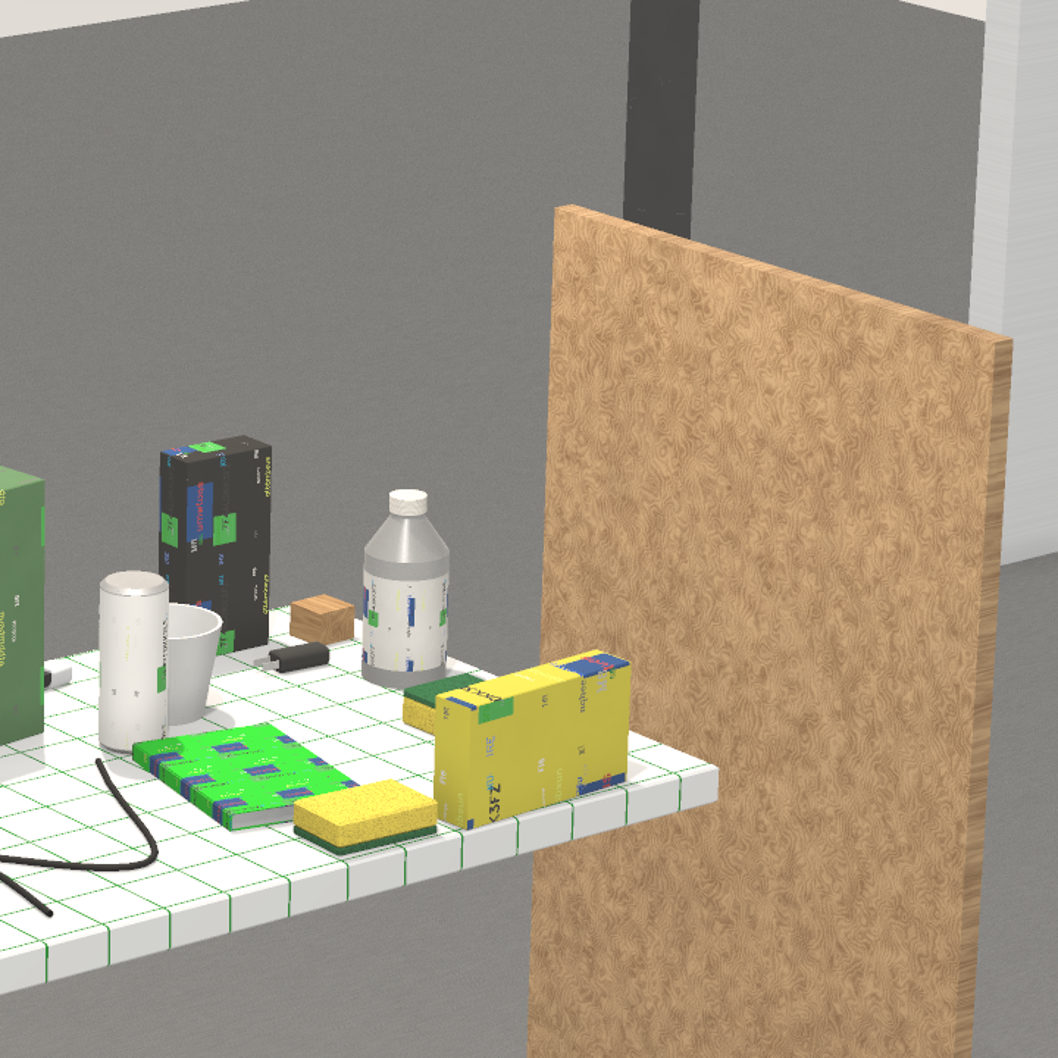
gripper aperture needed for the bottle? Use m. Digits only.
0.07
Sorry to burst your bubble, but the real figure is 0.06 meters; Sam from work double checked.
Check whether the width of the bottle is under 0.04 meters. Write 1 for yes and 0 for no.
0
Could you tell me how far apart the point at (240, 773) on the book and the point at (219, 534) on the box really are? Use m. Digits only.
0.3
